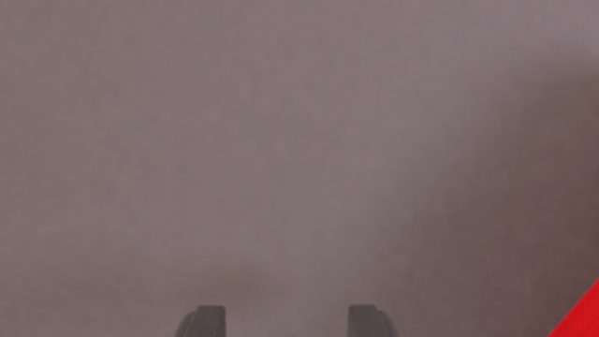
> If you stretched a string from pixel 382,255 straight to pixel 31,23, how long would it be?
about 234 mm
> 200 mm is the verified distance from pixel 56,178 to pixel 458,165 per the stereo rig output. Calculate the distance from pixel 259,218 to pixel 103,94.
about 109 mm
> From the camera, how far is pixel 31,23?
about 194 mm
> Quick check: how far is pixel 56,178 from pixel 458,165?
200 mm
